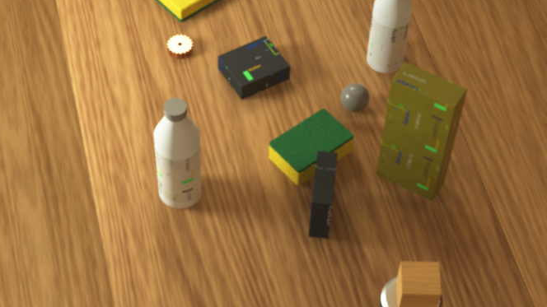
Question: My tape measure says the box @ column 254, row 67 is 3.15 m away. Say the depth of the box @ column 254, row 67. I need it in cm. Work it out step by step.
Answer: Depth = 315.0 cm (your figure)
Answer: 315.0 cm
